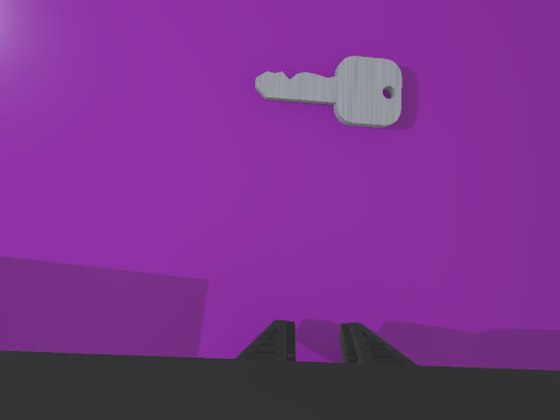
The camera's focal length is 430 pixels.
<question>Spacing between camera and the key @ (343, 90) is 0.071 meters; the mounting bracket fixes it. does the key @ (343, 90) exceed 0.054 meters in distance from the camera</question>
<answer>yes</answer>
